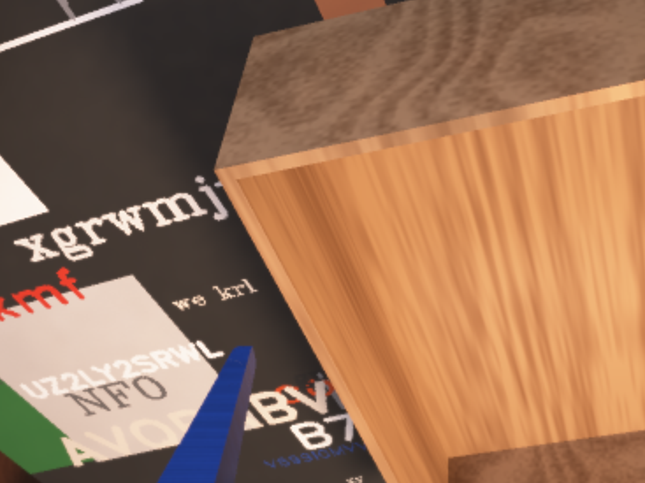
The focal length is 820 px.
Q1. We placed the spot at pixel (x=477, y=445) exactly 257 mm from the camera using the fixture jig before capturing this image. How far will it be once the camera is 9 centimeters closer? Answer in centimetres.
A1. 16.7 centimeters

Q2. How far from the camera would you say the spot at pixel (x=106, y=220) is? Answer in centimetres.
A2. 20.7 centimeters

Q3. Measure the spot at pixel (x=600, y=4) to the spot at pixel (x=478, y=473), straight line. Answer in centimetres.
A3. 16.5 centimeters

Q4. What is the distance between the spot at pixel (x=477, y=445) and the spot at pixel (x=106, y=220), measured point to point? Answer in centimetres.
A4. 13.2 centimeters

